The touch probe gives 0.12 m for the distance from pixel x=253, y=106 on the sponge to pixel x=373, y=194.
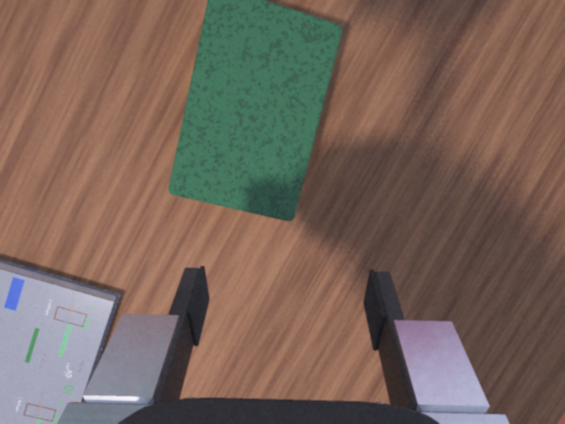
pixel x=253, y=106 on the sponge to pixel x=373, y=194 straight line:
0.12 m.
